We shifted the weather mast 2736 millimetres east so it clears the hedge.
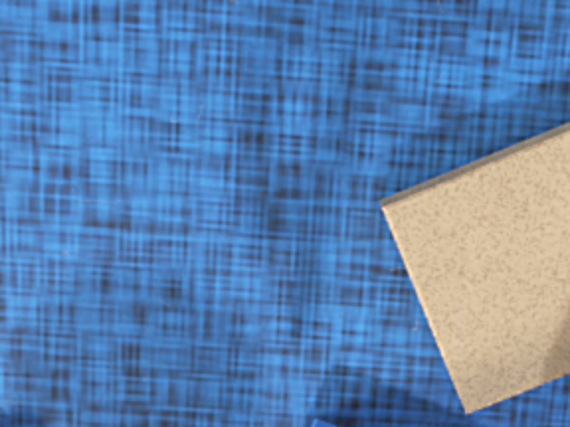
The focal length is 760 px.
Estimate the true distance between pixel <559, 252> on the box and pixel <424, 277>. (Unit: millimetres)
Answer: roughly 36 millimetres
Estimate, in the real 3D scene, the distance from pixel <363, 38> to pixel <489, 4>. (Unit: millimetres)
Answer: roughly 36 millimetres
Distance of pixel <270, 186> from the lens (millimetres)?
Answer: roughly 220 millimetres
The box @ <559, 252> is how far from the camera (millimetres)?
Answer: roughly 193 millimetres
